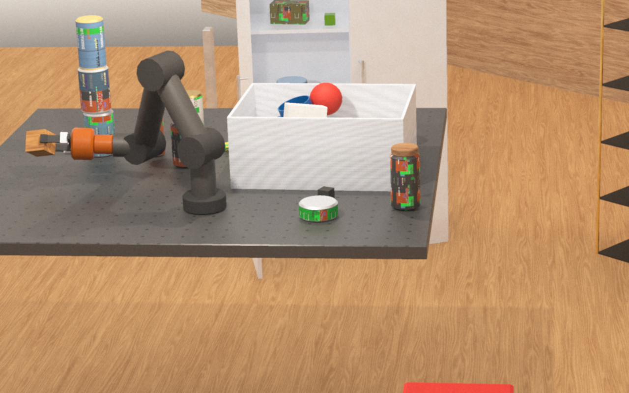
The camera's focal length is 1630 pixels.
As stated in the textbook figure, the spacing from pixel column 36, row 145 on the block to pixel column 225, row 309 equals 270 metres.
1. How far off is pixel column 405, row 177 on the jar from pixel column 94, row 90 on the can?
~0.87 metres
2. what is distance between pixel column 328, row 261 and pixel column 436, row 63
~0.76 metres
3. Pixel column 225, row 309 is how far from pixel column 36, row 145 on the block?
It looks closer to 1.51 metres, so I'd double-check that 270 metres.
